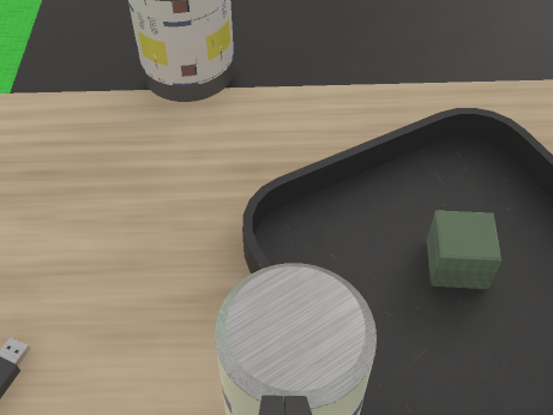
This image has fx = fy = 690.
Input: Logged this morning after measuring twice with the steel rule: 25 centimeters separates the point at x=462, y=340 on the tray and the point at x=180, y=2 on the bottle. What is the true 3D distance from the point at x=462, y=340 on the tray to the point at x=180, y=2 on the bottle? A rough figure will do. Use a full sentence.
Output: Measured point to point, the point at x=462, y=340 on the tray and the point at x=180, y=2 on the bottle are 25 centimeters apart.
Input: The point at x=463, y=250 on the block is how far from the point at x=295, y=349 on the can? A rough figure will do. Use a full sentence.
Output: The vector from the point at x=295, y=349 on the can to the point at x=463, y=250 on the block has a length of 17 centimeters.
